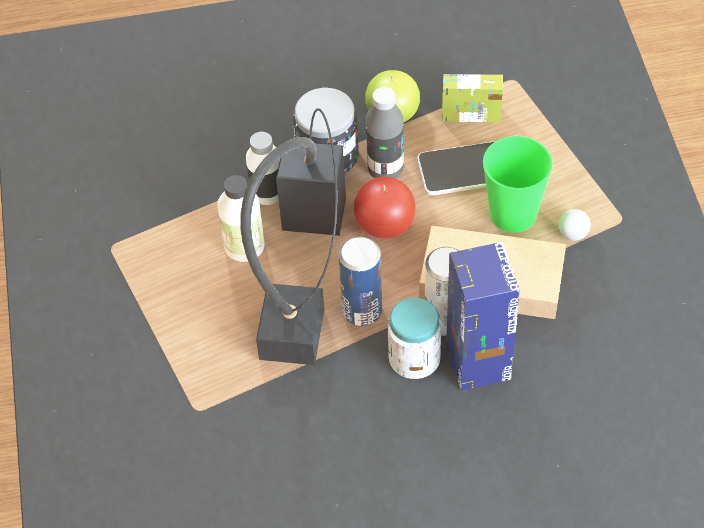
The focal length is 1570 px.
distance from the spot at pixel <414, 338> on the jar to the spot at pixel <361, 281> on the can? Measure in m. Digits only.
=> 0.1
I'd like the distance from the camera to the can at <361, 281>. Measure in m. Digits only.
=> 1.98
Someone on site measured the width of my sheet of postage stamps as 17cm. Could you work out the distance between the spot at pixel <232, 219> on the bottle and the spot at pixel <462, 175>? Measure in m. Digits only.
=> 0.35
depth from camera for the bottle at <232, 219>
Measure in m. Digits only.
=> 2.06
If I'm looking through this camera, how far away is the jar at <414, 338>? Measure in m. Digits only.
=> 1.94
